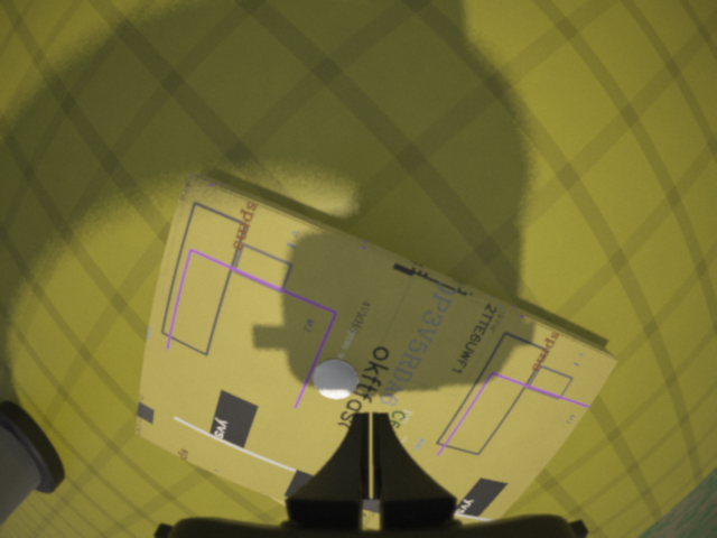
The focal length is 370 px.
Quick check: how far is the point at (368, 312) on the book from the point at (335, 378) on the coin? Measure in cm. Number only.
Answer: 3.2
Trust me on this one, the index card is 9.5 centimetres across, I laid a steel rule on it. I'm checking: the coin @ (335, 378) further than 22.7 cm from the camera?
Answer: no
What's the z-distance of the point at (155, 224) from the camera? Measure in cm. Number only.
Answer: 15.5
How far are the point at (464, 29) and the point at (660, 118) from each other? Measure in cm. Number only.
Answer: 11.3
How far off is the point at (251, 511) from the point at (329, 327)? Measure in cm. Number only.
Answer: 15.5
